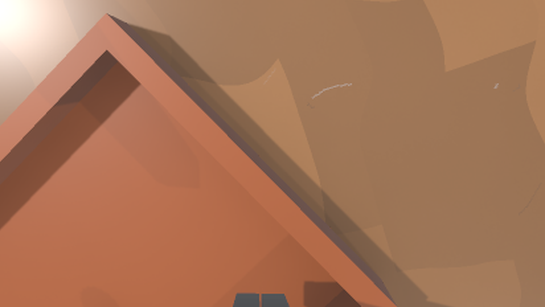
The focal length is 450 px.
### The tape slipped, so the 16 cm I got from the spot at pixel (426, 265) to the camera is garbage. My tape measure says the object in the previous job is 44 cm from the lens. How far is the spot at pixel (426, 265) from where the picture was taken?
14.2 cm

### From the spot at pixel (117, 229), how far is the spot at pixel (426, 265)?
9.5 cm

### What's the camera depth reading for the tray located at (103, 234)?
13.7 cm

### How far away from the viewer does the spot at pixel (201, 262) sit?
13.8 cm

